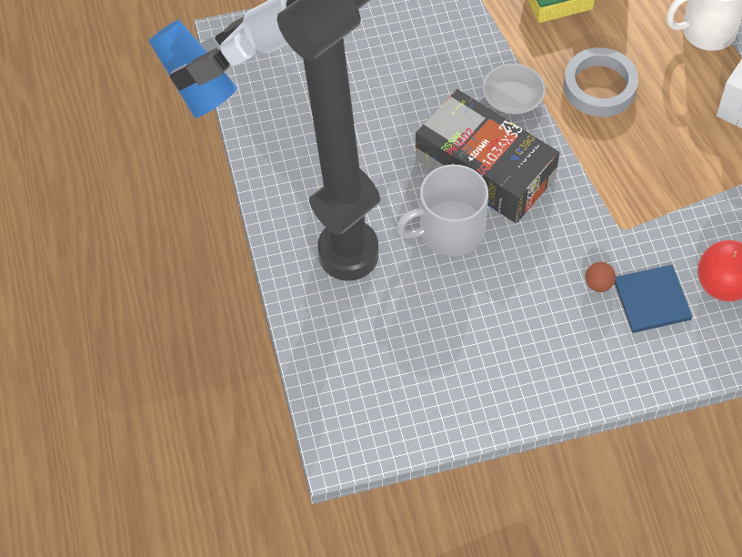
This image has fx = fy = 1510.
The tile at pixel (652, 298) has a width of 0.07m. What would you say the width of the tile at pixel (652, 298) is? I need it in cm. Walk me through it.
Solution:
Real span = 7.0 cm (given)
So the width is 7.0 cm.
